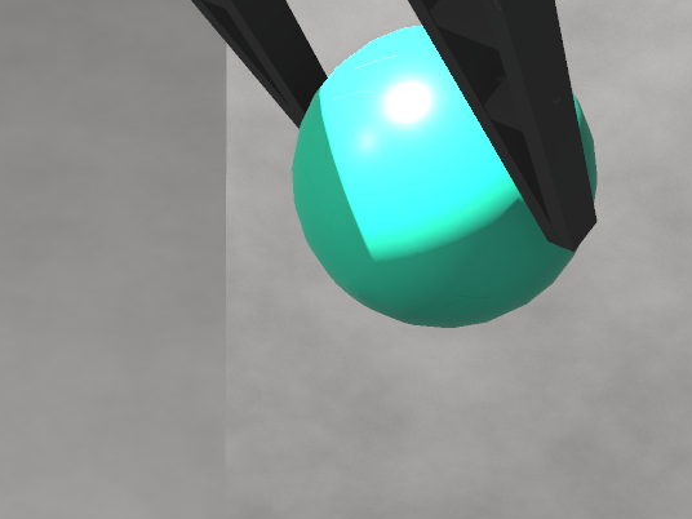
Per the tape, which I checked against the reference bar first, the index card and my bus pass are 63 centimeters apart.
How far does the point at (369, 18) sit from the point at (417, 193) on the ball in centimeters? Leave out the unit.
101.9
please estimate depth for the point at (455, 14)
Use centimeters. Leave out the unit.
35.3
